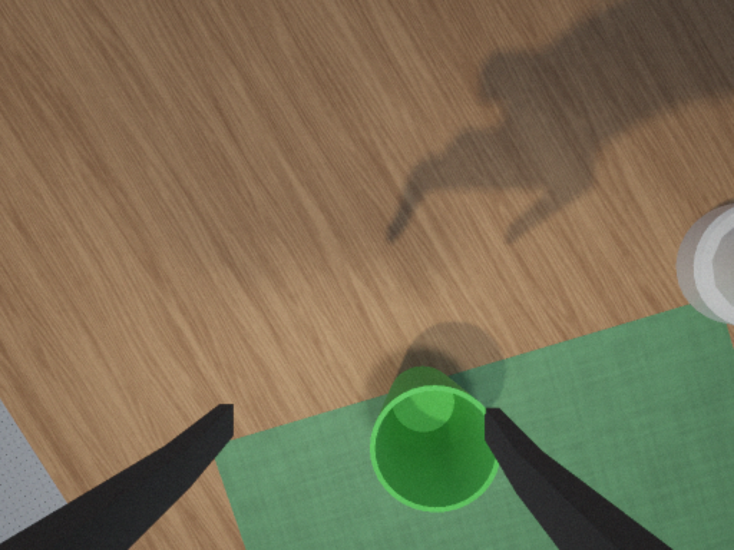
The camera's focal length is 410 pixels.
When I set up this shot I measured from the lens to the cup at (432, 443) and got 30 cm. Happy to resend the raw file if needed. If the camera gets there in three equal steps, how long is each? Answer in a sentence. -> That would be 10 cm.
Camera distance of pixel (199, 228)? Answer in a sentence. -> The depth is 31.7 cm.
